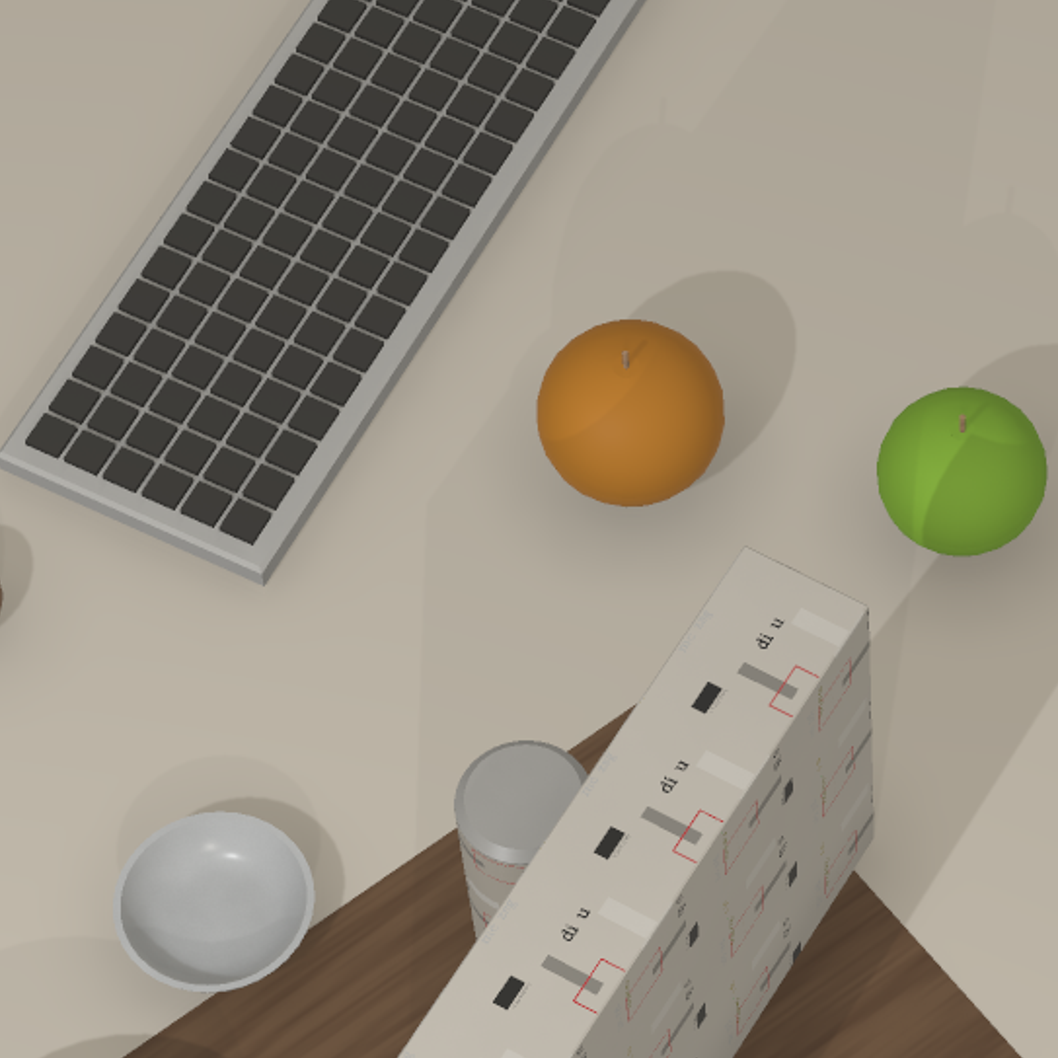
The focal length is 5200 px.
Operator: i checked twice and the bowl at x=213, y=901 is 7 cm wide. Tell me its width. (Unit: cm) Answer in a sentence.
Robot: In reality, the bowl at x=213, y=901 is 7 centimetres wide.
